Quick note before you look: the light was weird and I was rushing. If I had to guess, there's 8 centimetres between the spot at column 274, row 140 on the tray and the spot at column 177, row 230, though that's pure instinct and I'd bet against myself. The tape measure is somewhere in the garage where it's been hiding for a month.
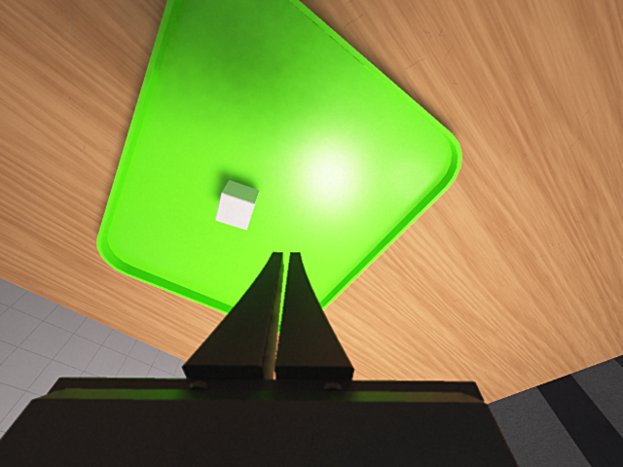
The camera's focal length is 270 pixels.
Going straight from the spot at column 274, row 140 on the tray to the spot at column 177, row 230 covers 12 centimetres.
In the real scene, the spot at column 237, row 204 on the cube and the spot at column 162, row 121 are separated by 8 centimetres, point to point.
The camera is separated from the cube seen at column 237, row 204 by 21 centimetres.
